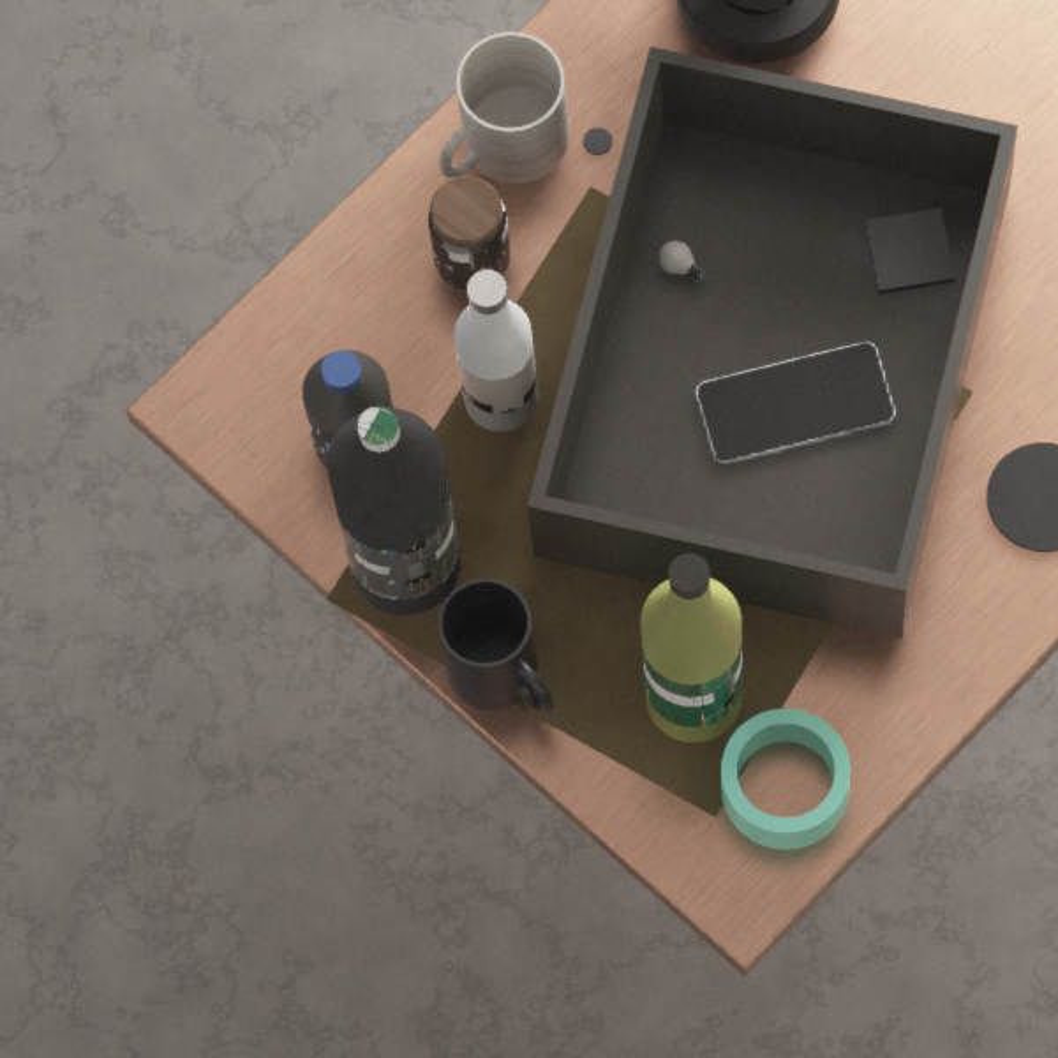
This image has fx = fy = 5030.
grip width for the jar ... 0.06 meters
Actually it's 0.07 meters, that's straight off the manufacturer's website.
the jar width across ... 0.07 meters
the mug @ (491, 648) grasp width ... 0.08 meters
